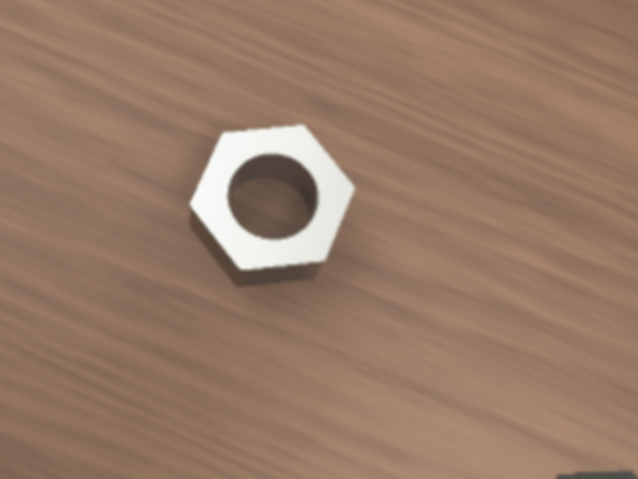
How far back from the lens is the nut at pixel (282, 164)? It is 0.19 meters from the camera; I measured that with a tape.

0.19 meters

